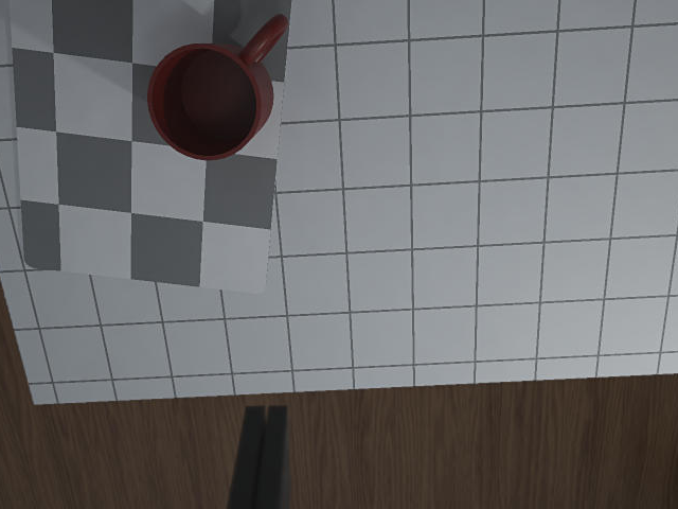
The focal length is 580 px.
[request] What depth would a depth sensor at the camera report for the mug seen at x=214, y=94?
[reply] I'd estimate 0.435 m.
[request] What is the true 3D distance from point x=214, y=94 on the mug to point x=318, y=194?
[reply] roughly 0.109 m
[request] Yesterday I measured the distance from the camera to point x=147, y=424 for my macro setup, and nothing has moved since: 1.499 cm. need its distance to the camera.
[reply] It looks closer to 1.499 m, so I'd double-check that 1.499 cm.
